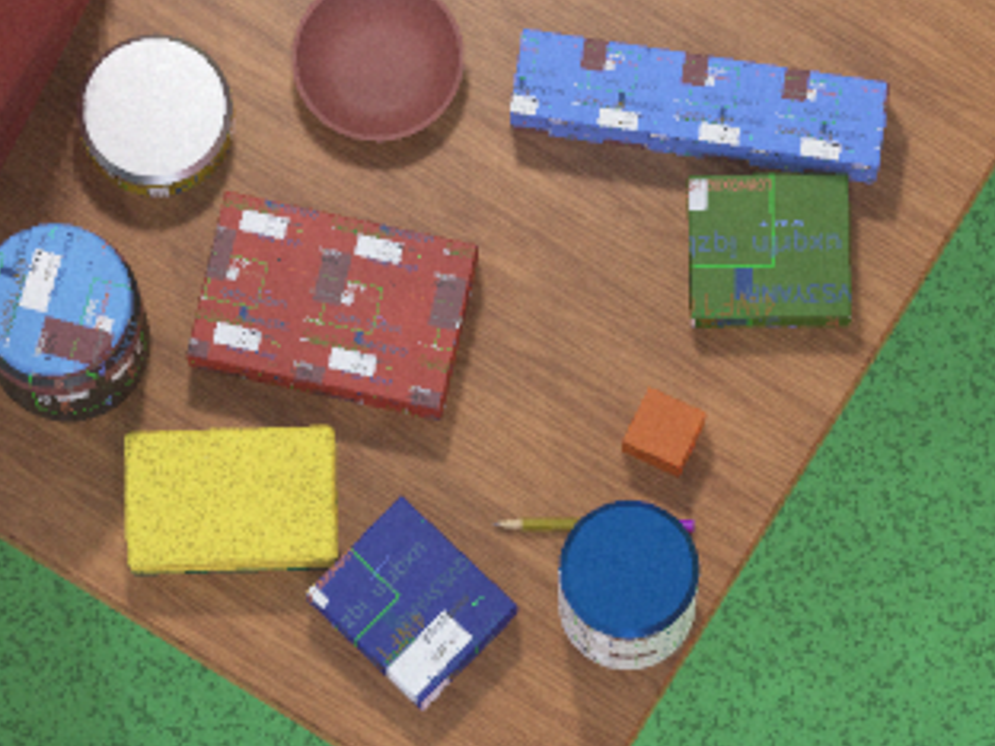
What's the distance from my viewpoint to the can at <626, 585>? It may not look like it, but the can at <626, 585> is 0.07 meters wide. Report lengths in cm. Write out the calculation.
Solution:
Actual size = 7.0 cm (from the question)
Opposite edges: (559, 585), (696, 585)
Size in the image = 696 - 559 = 137 px
Focal length ≈ 6250 px
Distance from the camera = focal length * actual size / size in the image = 6250 * 7.0 / 137 = 319.3 cm
